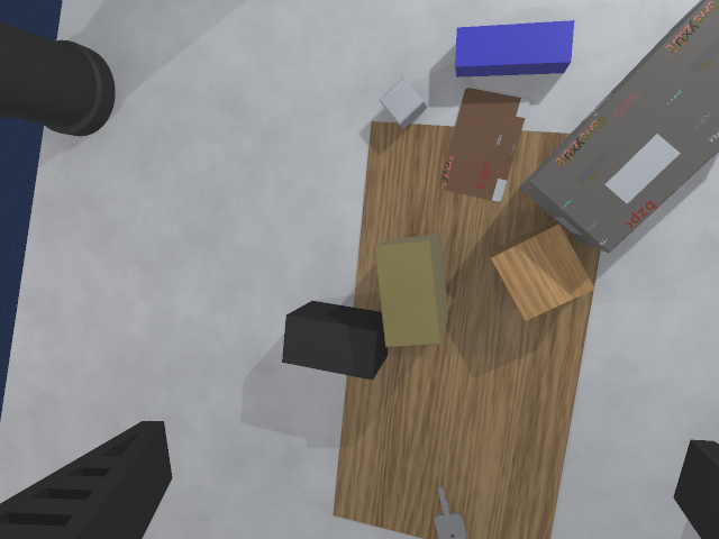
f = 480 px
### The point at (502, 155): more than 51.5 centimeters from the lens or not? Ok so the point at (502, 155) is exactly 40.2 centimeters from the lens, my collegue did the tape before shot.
no

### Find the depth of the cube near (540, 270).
around 35.5 centimeters

